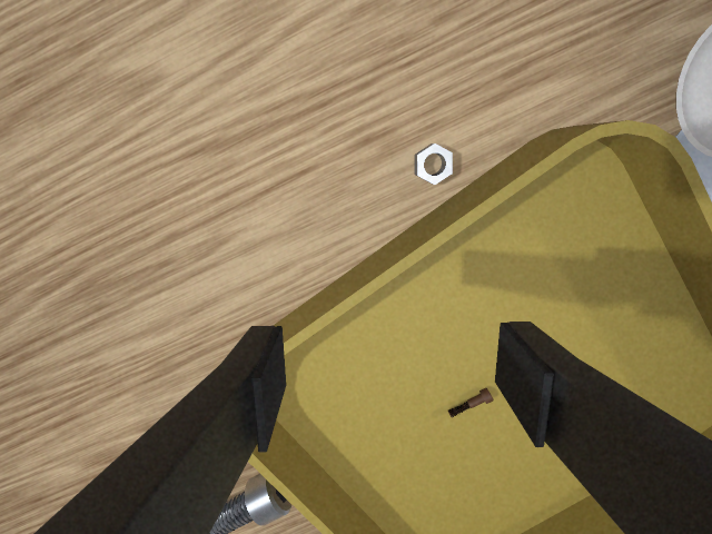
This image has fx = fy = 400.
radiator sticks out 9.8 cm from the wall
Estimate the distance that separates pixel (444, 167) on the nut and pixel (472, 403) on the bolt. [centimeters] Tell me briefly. approx 15.4cm
